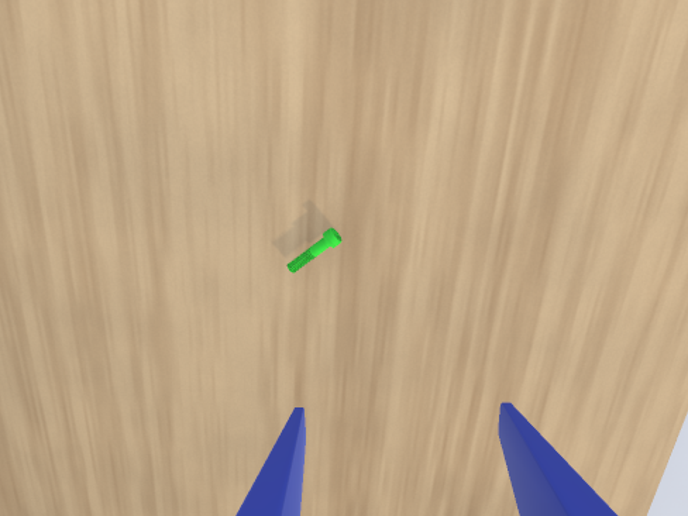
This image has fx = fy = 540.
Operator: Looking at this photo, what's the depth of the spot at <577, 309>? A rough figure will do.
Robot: roughly 19 centimeters
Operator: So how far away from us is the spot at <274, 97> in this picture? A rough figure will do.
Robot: roughly 17 centimeters
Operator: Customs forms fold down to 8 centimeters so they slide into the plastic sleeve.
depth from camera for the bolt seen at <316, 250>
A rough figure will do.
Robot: roughly 18 centimeters
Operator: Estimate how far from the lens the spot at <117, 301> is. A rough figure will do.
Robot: roughly 20 centimeters
